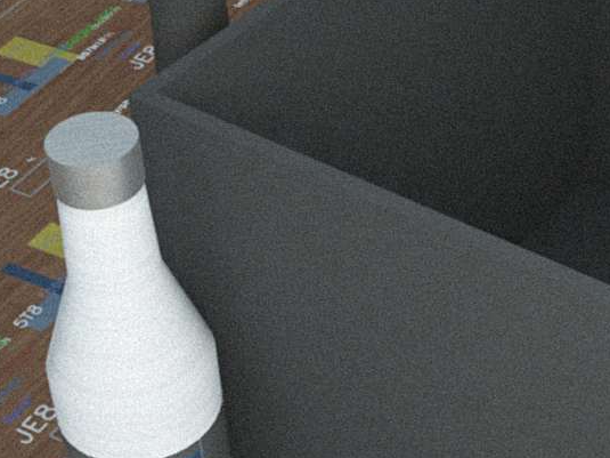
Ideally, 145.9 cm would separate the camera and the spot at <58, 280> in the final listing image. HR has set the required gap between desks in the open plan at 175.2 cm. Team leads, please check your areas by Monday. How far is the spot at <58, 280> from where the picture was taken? 201.8 cm
